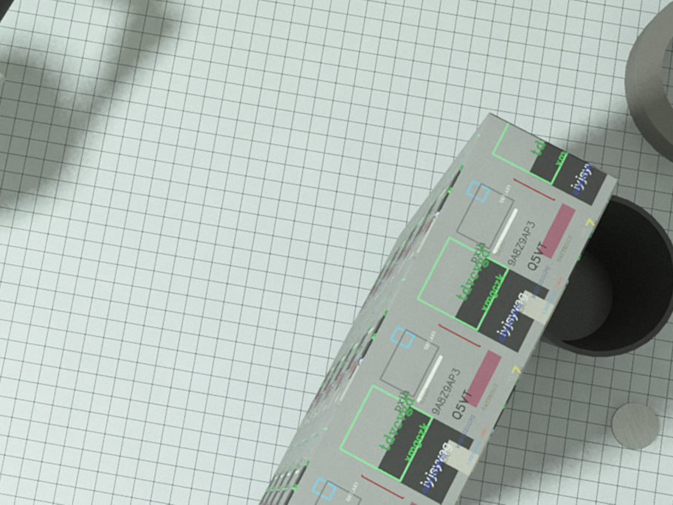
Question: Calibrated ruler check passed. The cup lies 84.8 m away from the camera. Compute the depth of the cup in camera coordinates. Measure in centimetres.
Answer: It looks closer to 84.8cm, so I'd double-check that 84.8 m.

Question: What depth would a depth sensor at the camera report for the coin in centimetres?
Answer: about 84.4cm

